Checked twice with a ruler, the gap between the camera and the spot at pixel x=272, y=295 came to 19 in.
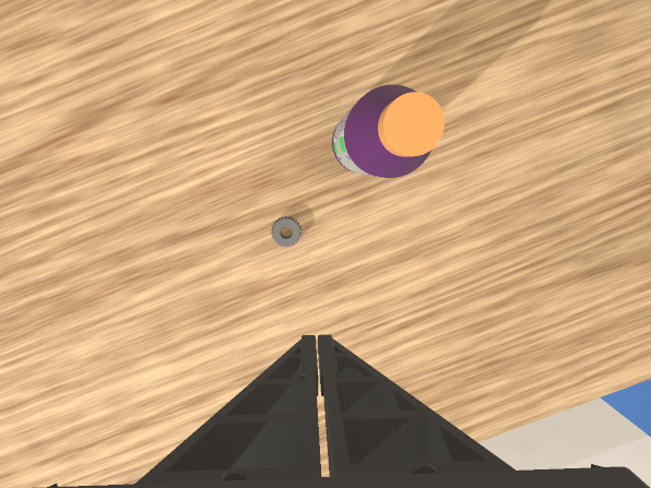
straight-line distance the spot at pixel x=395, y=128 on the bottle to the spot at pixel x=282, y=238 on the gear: 9.2 in
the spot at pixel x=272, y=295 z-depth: 19 in
